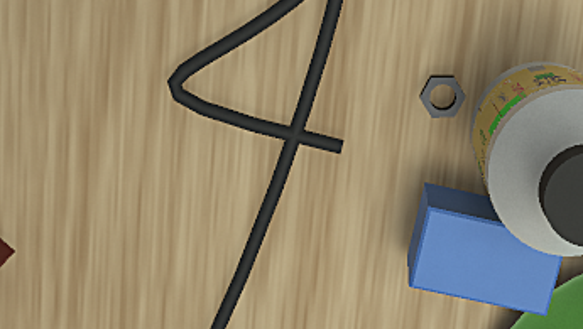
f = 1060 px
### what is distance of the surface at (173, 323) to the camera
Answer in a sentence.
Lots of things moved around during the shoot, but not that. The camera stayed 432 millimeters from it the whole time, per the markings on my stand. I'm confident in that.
Measured from the camera, the surface at (173, 323) is 432 millimeters away.

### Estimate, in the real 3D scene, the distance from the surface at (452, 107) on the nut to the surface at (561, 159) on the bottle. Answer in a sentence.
Taking depth into account, the surface at (452, 107) on the nut and the surface at (561, 159) on the bottle are 104 millimeters apart.

